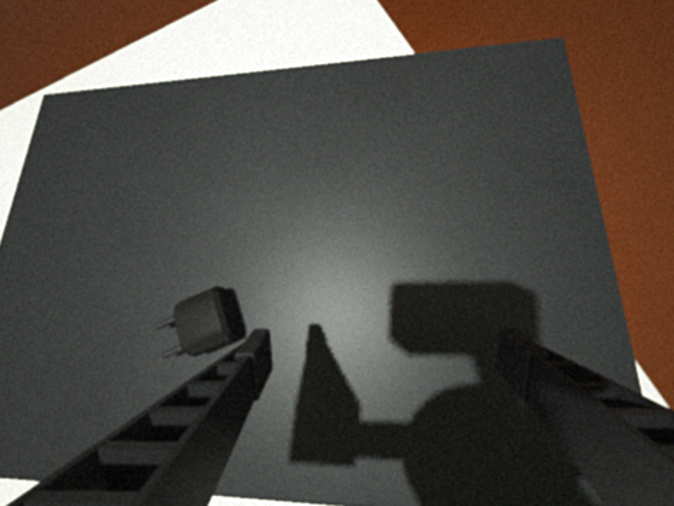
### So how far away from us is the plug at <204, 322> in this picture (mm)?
166 mm

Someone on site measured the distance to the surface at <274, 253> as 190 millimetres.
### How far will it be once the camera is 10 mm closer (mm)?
180 mm

